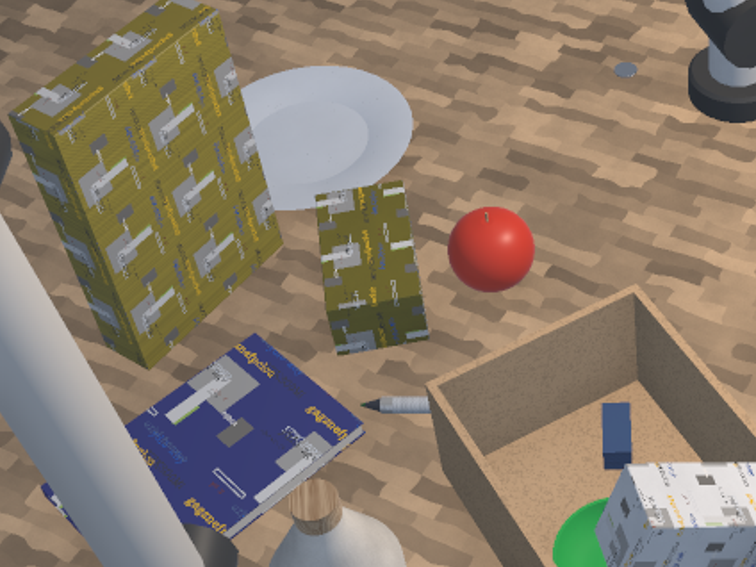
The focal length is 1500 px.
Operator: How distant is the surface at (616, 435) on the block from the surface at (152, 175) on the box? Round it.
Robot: ~0.5 m
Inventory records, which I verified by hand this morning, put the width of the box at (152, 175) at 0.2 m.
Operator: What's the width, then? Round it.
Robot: 0.2 m
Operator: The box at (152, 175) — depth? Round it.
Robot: ~1.3 m
